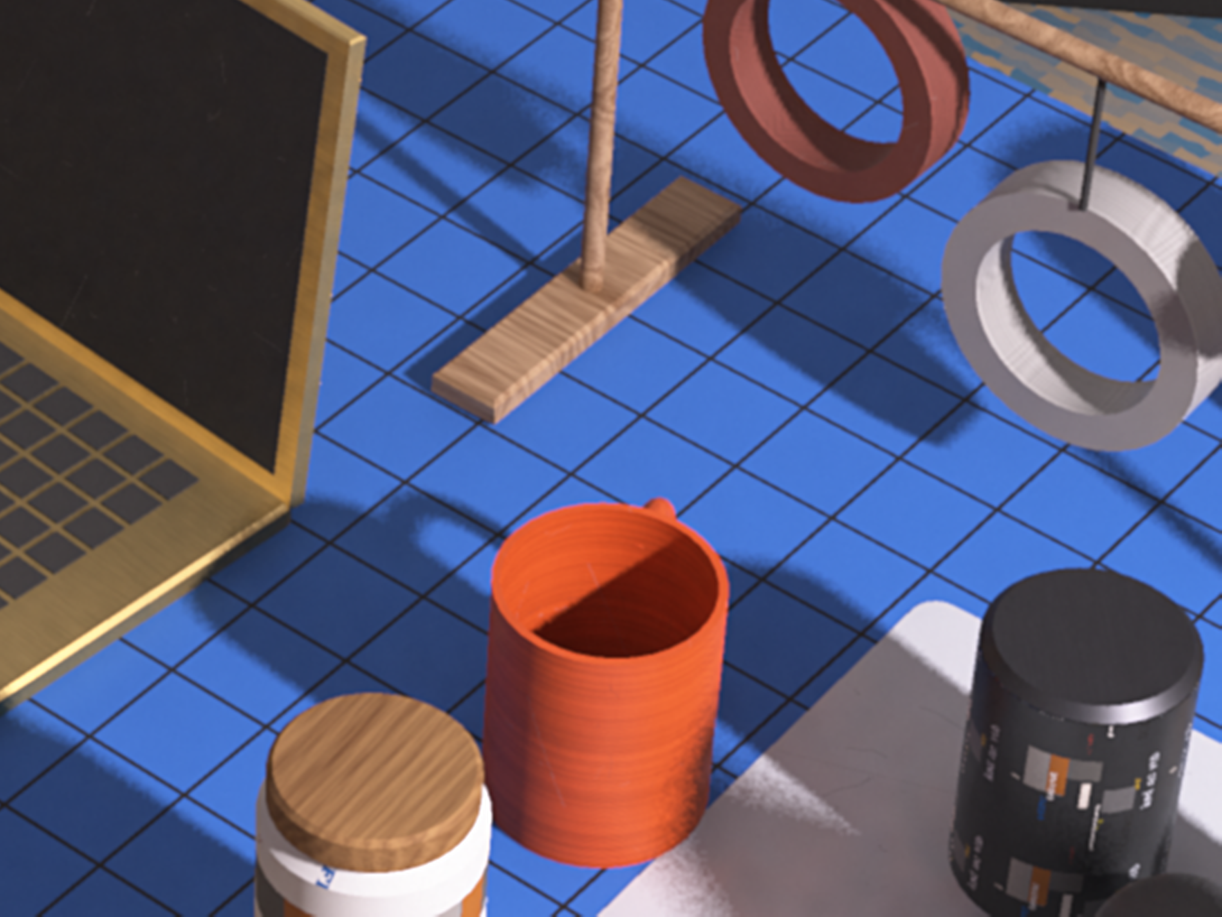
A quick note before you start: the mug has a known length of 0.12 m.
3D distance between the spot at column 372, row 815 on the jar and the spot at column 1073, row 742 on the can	0.23 m.
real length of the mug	0.12 m.
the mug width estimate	0.07 m.
